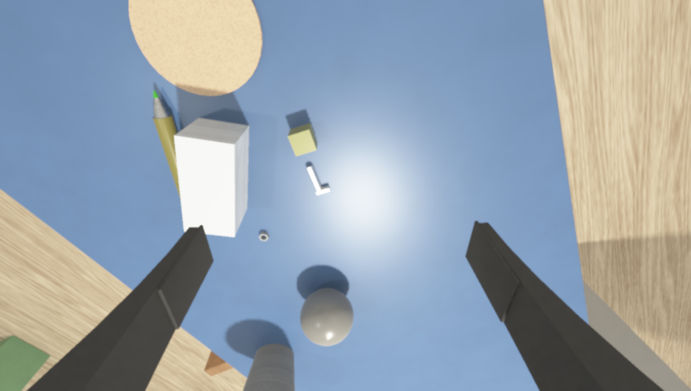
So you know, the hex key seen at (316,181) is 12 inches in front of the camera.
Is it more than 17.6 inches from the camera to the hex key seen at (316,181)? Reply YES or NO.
NO
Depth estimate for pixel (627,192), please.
about 50.5 inches
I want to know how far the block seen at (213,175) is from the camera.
about 9.7 inches
